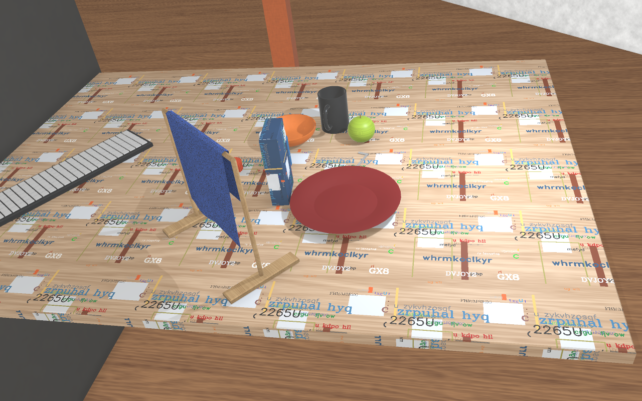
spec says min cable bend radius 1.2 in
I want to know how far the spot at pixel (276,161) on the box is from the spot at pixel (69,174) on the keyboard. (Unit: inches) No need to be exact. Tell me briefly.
Looks like 24 in.
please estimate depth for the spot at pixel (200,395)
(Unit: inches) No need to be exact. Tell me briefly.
Depth: 76 in.
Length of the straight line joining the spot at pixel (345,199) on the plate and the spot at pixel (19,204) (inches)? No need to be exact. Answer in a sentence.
They're about 31 in apart.
